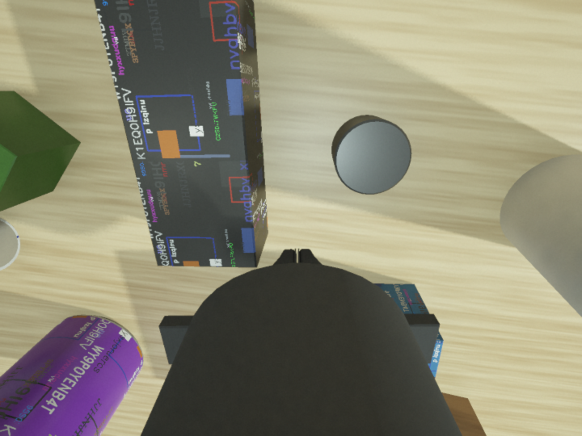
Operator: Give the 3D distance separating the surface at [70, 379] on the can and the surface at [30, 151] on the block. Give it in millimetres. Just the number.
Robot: 124
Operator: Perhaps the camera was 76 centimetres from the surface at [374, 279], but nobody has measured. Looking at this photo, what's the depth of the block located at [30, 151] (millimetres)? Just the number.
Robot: 129
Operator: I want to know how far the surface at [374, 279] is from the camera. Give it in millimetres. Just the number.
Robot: 177
